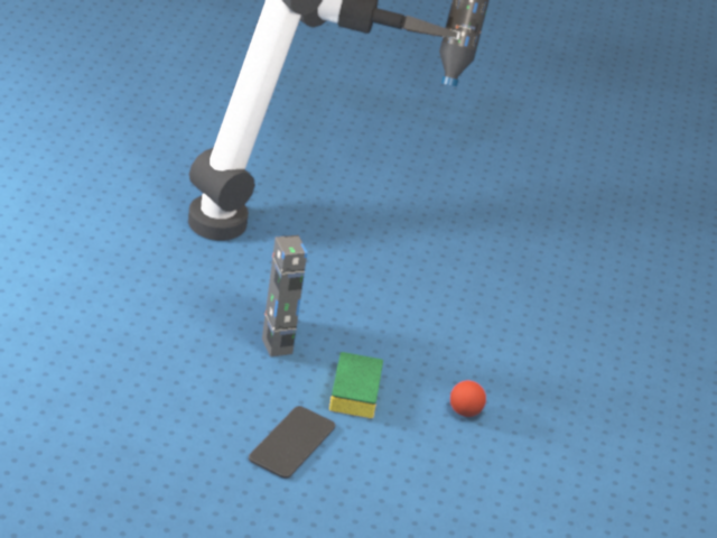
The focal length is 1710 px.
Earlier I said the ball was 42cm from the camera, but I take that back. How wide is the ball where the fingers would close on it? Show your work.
Distance from the camera: about 265.7 cm
Endpoints: (450, 399), (485, 399)
Size in the image = 485 - 450 = 35 px
Physical size = distance from the camera * size in the image / focal length = 265.7 * 35 / 1710 = 5.4 cm
